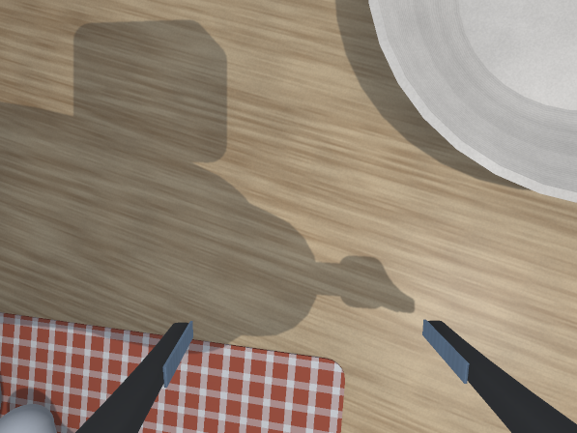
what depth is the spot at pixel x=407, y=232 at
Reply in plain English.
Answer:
The camera is separated from the spot at pixel x=407, y=232 by 12.7 centimeters.
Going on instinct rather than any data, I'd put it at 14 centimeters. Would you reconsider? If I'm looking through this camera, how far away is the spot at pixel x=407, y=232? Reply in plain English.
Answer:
The camera is separated from the spot at pixel x=407, y=232 by 12.7 centimeters.
